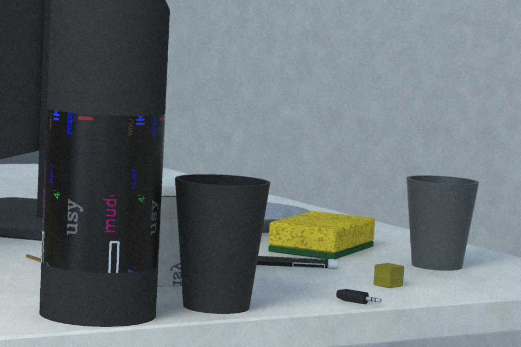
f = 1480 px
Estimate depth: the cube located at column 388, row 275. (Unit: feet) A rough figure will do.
Estimated at 4 feet.
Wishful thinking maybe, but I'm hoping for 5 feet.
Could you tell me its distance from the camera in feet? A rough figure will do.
I'd estimate 4 feet.
